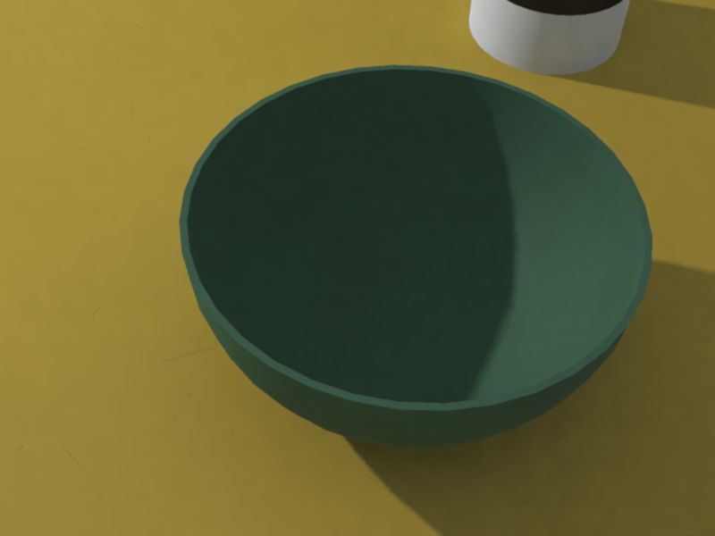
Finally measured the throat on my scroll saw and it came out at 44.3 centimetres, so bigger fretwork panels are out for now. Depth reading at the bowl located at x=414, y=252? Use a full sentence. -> The camera is separated from the bowl located at x=414, y=252 by 51.4 centimetres.
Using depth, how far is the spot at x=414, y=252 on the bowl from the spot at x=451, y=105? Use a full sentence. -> Going straight from the spot at x=414, y=252 on the bowl to the spot at x=451, y=105 covers 7 centimetres.
